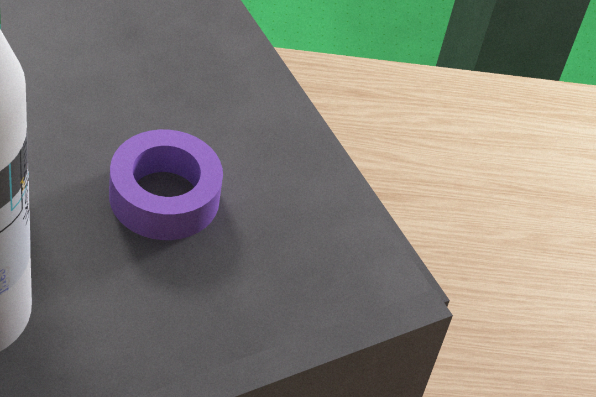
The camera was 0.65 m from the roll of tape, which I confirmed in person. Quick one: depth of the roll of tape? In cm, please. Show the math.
Depth = 65.0 cm (given)
No estimate is needed, so the answer is 65.0 cm.
